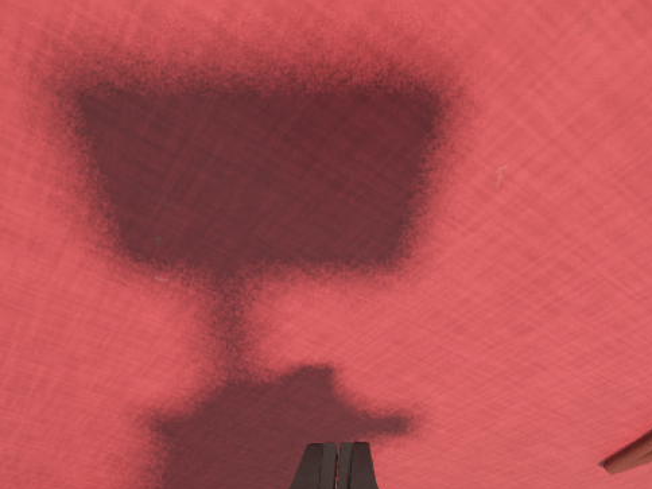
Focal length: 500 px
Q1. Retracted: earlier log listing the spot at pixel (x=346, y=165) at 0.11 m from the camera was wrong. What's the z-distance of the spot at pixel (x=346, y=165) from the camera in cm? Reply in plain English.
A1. 9.2 cm from the camera.

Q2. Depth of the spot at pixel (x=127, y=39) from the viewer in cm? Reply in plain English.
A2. That's 8 cm.

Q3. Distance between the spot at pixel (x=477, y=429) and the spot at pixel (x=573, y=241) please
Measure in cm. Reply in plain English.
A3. Roughly 8.9 cm in a straight line.

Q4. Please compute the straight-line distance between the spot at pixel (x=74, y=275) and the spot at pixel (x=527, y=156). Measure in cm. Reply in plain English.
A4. approx 10.3 cm

